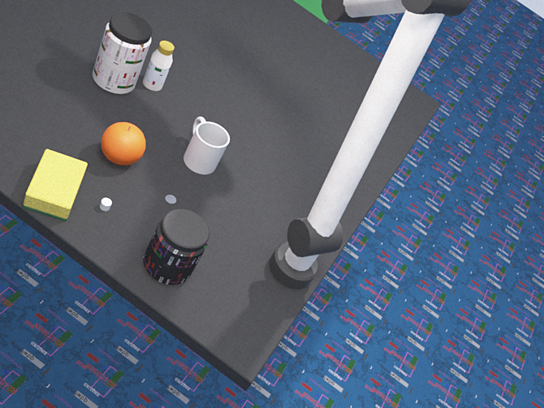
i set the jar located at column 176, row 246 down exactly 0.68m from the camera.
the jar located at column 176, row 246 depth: 0.68m
